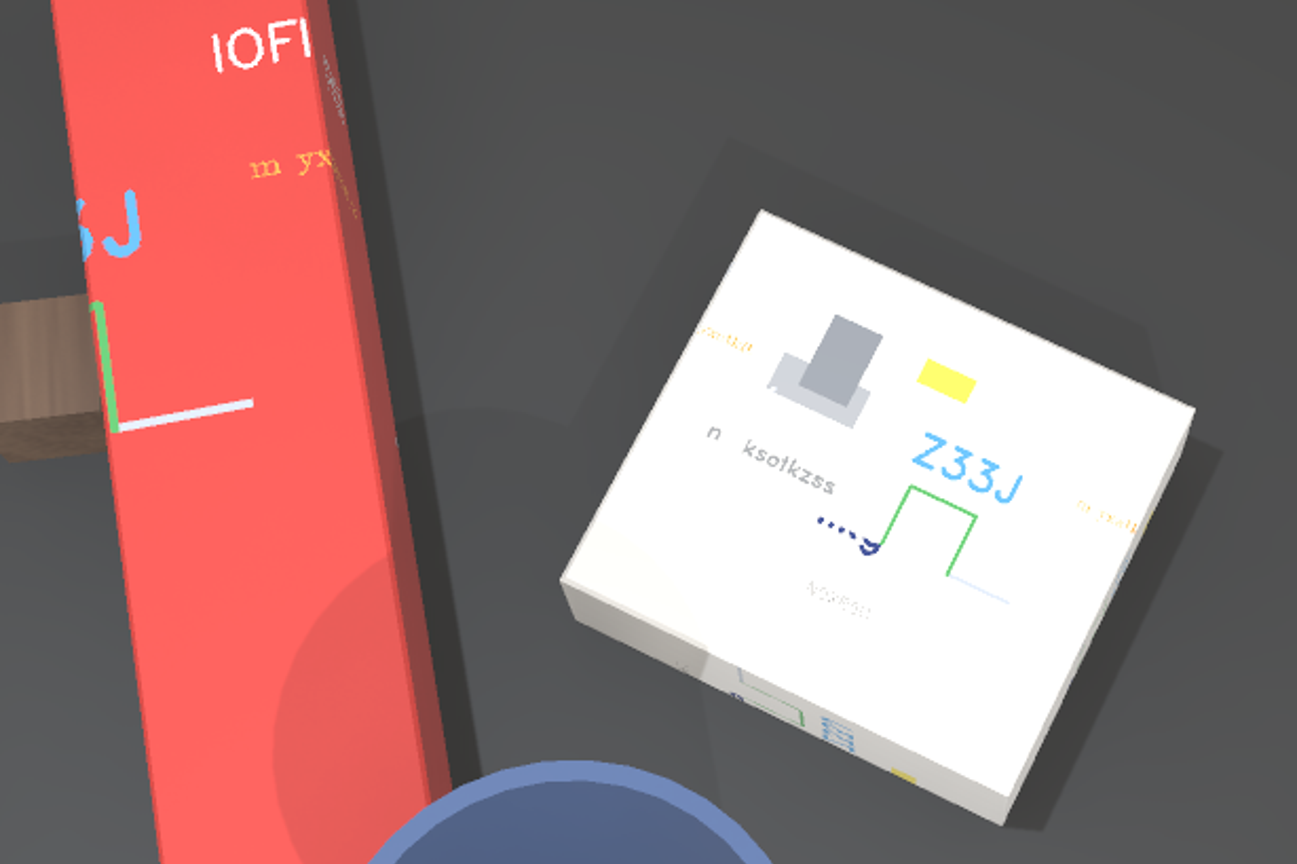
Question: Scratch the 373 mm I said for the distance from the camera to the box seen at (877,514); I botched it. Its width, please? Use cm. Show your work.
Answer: Distance from the camera ≈ 50.4 cm
Endpoints: (656, 404), (1101, 618)
Size in pixels = √((1101 − 656)² + (618 − 404)²) = 494 px
Focal length ≈ 2940 px
True size = distance from the camera × size in pixels ÷ focal length = 50.4 × 494 ÷ 2940 = 8.5 cm
